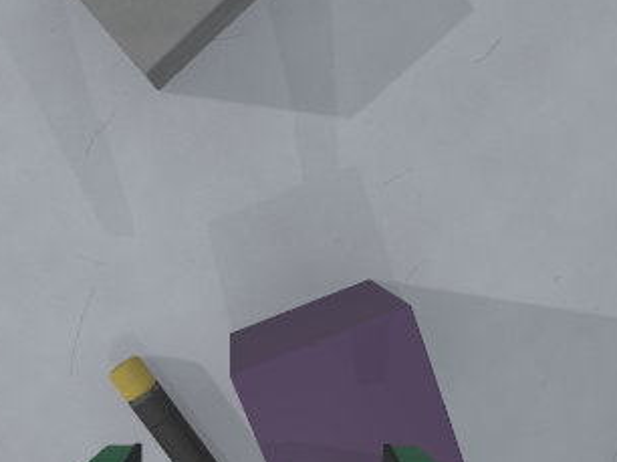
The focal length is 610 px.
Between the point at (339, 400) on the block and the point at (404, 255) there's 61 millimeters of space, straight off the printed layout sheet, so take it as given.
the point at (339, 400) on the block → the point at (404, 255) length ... 61 millimeters
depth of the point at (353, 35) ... 184 millimeters
